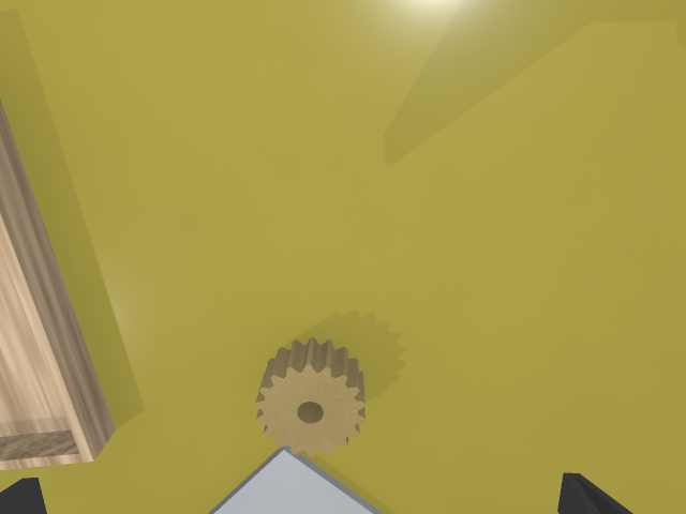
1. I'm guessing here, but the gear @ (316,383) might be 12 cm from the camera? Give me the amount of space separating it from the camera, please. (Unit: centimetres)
17.2 cm.
